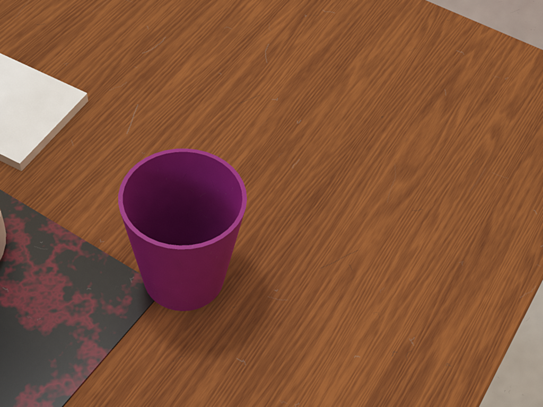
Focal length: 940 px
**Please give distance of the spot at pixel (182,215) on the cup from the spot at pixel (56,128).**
15.9 centimeters

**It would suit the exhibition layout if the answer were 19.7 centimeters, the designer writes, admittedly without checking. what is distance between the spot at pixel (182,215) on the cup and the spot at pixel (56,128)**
15.9 centimeters

